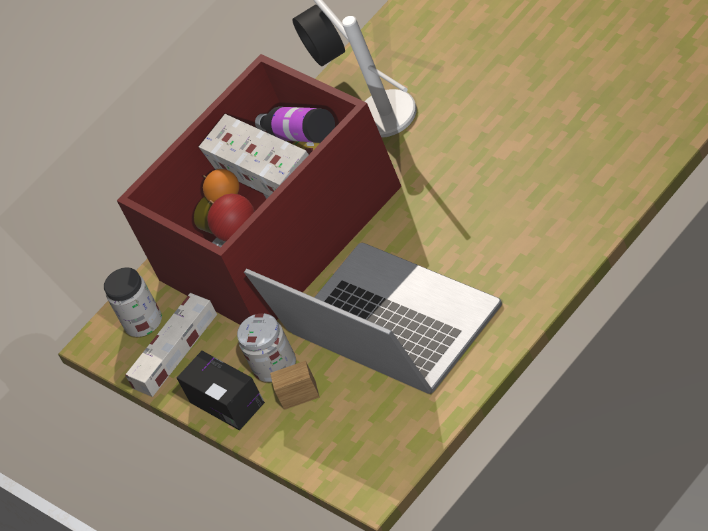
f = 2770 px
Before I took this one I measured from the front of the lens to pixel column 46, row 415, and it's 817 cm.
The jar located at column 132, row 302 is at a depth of 665 cm.
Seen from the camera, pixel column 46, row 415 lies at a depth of 817 cm.
